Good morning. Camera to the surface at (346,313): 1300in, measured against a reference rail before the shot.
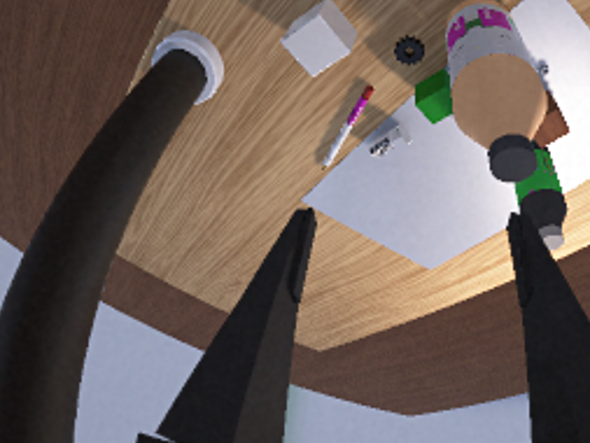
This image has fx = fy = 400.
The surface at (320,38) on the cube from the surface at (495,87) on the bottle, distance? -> about 6.9in
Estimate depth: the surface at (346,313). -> About 34.3in, going by the photo. Is 1300in a typo?
